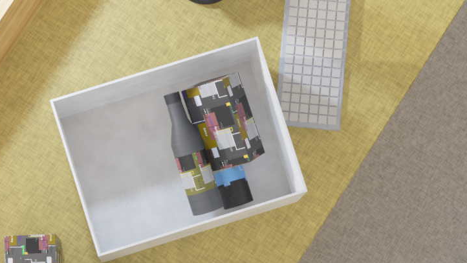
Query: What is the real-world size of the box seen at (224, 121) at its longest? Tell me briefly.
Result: My estimate is 0.17 m.
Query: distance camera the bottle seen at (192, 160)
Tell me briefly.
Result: Looks like 2.94 m.
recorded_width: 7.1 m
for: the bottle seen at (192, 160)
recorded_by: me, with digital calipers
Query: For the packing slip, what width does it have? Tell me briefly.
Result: It looks closer to 0.06 m, so I'd double-check that 7.1 m.
